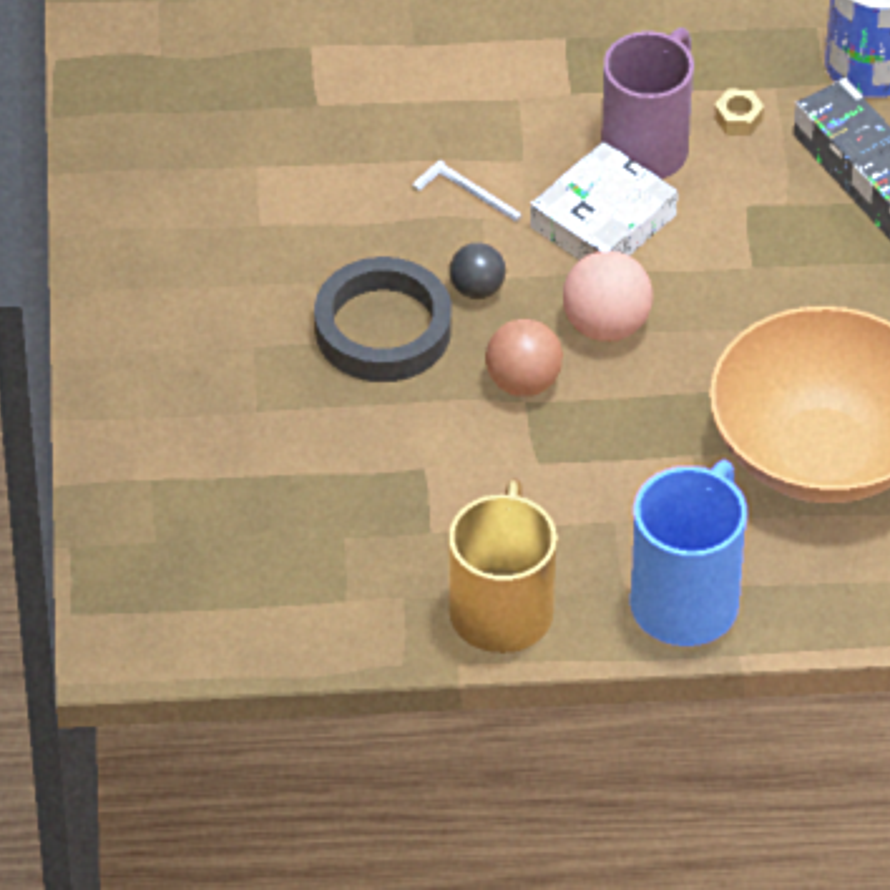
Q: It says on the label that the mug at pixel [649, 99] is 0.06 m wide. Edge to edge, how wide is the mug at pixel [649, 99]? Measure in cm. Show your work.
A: Physical size = 6.0 cm (given)
There's nothing to calculate: the width is 6.0 cm.
